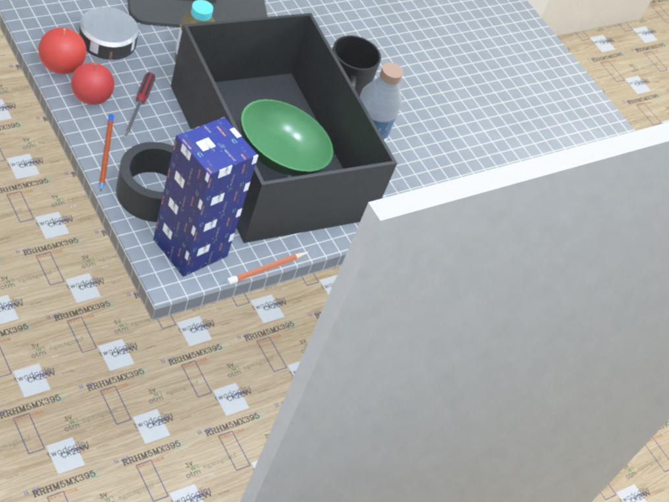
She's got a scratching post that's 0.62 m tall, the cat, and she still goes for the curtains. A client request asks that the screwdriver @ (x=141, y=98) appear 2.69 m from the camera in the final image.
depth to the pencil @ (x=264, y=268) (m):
1.54
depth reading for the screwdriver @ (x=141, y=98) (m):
1.67
